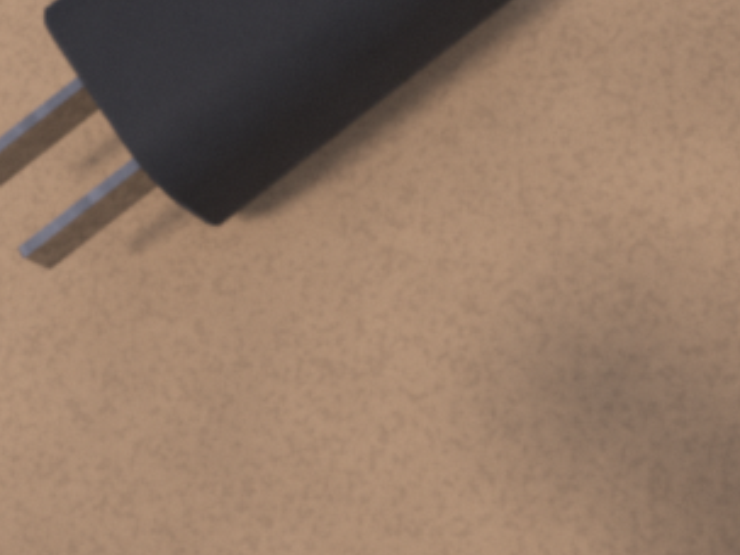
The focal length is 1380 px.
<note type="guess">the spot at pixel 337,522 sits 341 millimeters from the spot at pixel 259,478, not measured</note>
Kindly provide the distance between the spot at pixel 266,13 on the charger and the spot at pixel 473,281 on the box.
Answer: 38 millimeters
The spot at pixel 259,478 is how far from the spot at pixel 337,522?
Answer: 10 millimeters
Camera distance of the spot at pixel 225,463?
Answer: 157 millimeters
